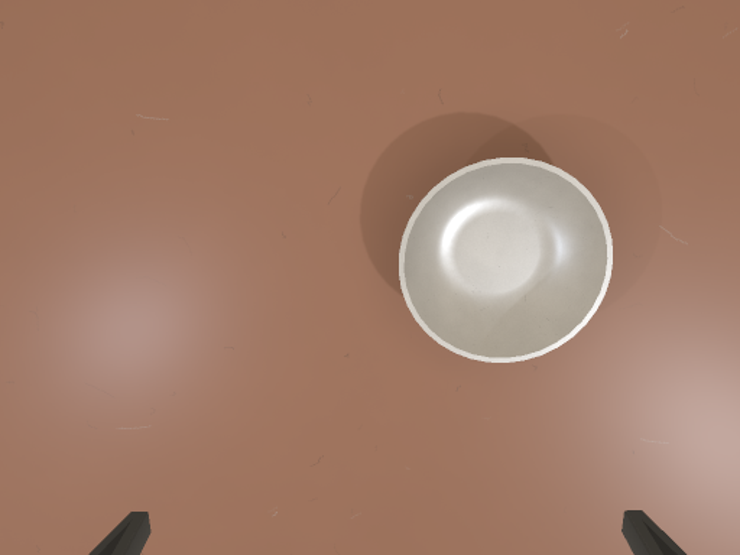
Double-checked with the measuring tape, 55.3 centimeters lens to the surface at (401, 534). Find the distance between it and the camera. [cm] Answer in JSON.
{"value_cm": 55.3}

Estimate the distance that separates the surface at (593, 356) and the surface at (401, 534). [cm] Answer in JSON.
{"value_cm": 22.9}

